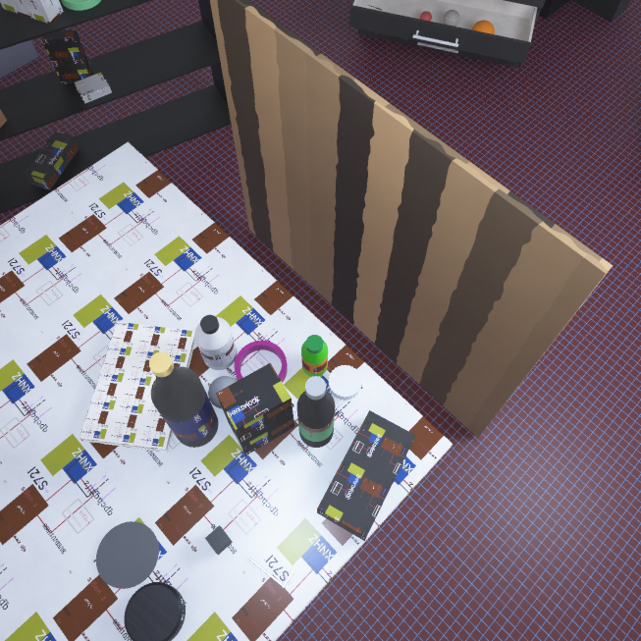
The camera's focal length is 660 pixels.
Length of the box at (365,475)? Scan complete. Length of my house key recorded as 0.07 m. approximately 0.185 m
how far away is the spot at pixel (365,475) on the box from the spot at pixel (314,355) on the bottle approximately 0.212 m
